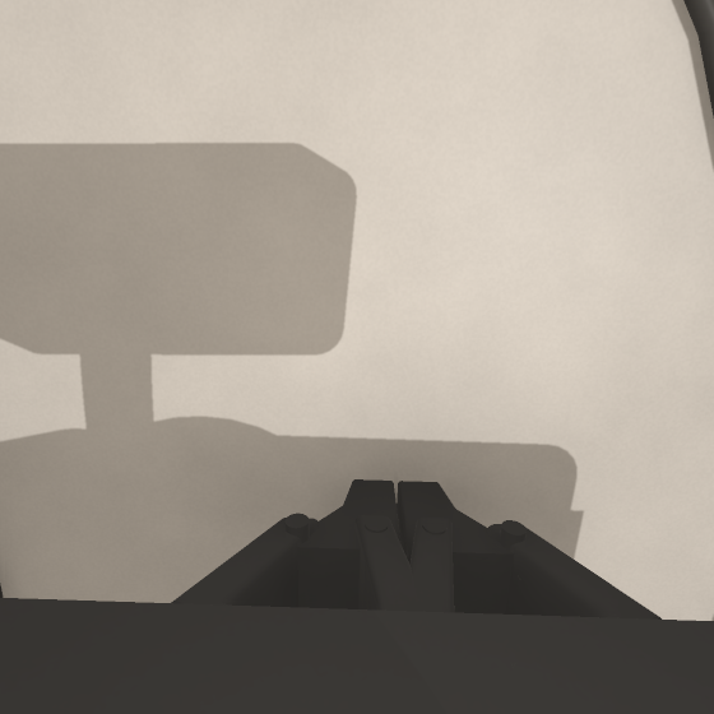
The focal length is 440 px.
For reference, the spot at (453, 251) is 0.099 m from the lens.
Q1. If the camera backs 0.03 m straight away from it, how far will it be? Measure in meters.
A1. 0.129 m.

